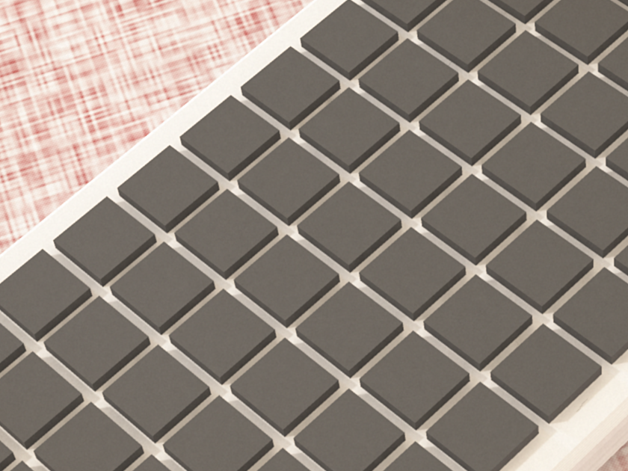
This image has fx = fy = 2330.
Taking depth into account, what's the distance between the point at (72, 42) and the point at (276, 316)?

Roughly 110 mm.

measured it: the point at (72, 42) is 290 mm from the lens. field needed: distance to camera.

290 mm.

